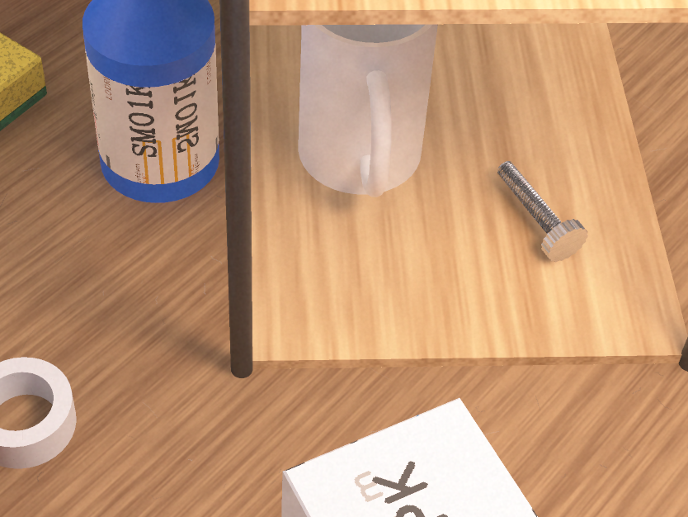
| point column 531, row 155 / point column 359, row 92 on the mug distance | 12.9 cm |
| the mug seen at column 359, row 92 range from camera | 68.1 cm |
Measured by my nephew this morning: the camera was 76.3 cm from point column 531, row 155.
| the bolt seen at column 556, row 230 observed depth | 70.1 cm |
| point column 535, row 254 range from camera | 71.9 cm |
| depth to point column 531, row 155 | 76.3 cm |
